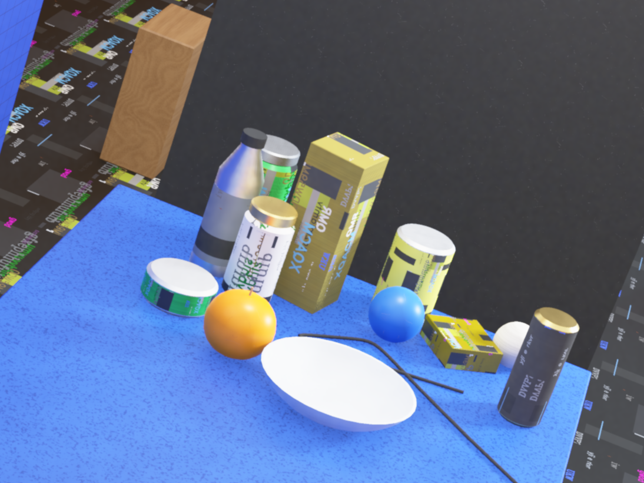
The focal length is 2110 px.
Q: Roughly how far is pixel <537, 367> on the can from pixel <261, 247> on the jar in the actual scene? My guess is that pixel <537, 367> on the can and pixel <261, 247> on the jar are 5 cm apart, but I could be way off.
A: Around 35 cm.
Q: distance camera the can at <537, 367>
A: Roughly 238 cm.
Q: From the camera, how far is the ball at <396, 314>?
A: The ball at <396, 314> sits about 247 cm away.
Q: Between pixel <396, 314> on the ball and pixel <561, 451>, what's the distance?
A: About 25 cm apart.
